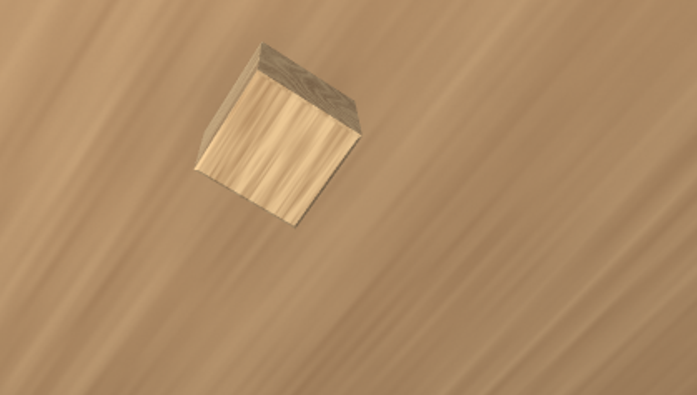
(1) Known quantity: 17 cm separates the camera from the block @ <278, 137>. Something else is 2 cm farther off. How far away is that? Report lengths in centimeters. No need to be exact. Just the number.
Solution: 19
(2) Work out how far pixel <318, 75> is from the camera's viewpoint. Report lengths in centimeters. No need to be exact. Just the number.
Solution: 19
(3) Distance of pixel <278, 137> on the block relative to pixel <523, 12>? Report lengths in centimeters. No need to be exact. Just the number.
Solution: 6
